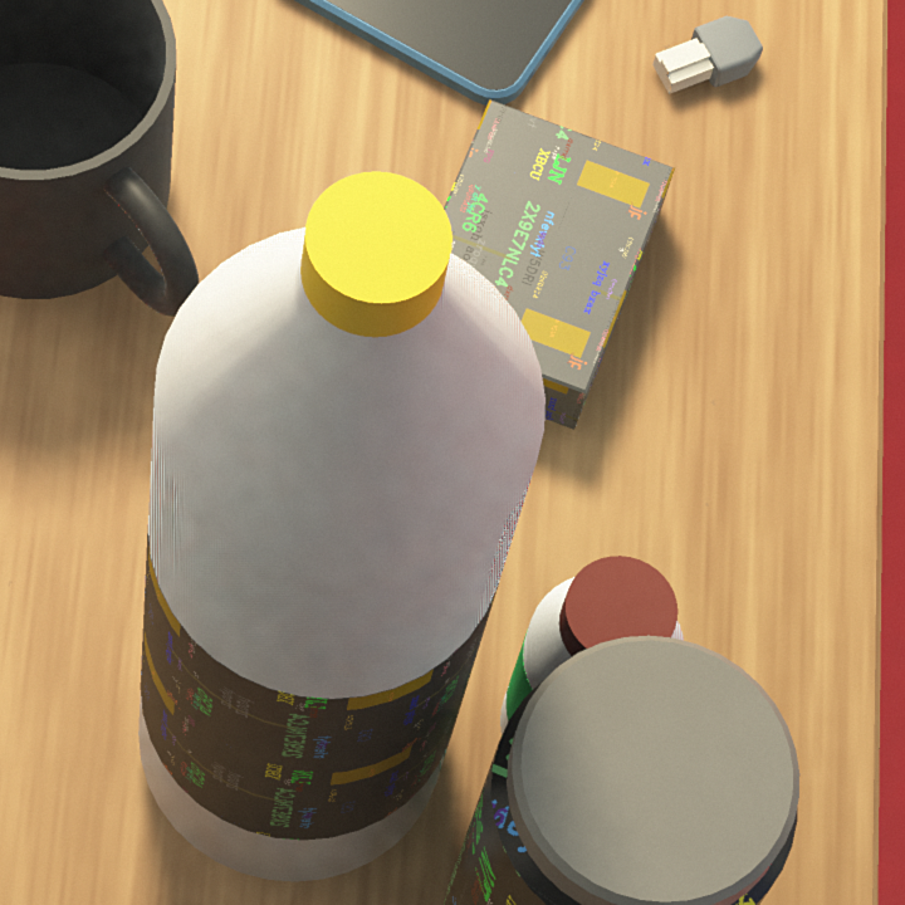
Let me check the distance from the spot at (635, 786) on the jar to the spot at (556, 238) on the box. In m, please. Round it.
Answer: 0.24 metres
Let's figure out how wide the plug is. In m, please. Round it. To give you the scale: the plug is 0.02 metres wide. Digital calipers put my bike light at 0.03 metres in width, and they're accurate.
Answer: 0.02 metres
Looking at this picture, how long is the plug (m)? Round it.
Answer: 0.04 metres
